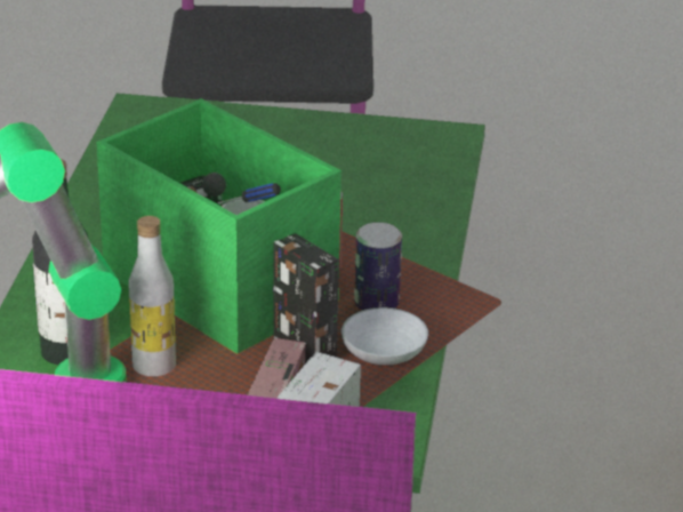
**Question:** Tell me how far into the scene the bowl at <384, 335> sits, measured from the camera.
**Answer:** 2.78 m

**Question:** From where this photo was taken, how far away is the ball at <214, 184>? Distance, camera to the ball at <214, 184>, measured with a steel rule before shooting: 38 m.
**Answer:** That 38 m doesn't fit this picture. I'd estimate 2.83 m.

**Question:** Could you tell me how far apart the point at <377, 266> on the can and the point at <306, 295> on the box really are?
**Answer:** 0.17 m

